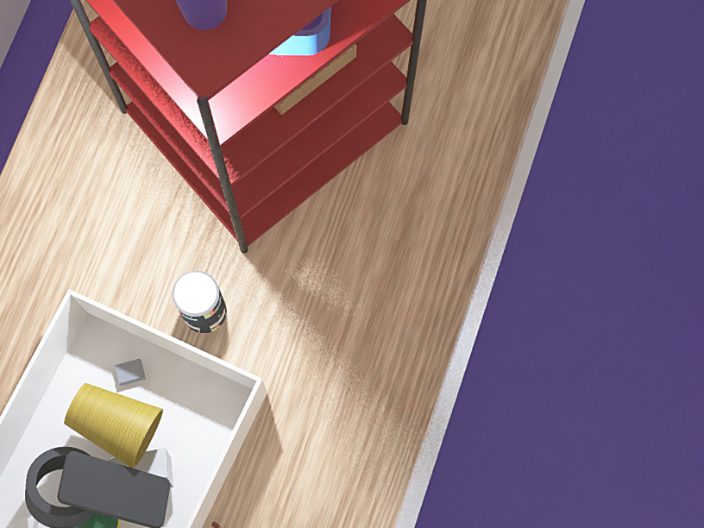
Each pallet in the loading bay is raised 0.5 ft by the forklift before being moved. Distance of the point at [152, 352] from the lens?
5.7 ft
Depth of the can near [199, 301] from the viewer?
5.4 ft
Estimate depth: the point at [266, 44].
4.1 ft
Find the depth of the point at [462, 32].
6.2 ft
